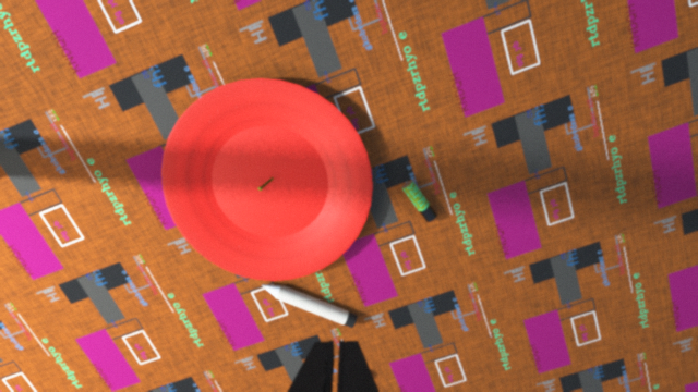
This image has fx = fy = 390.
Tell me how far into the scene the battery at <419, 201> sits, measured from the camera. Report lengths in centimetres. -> 42.5 cm
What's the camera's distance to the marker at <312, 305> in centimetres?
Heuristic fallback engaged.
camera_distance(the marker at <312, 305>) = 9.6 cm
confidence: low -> 46.1 cm
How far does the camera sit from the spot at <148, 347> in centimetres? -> 49.6 cm
